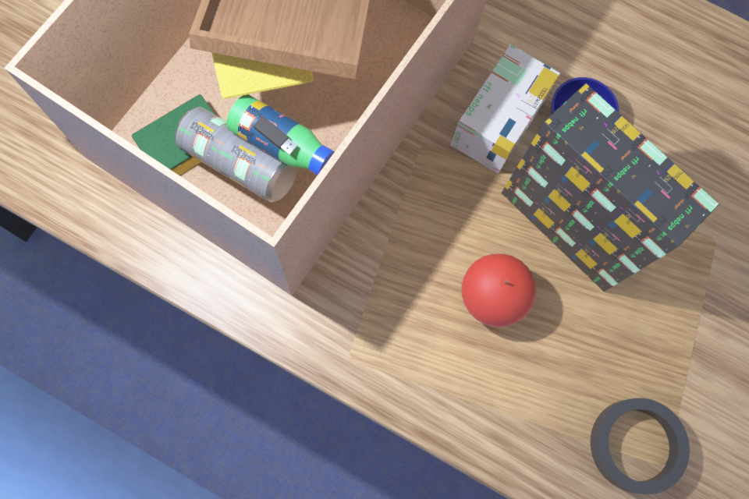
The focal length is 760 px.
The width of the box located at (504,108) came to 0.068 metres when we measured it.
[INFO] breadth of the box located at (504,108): 0.068 metres
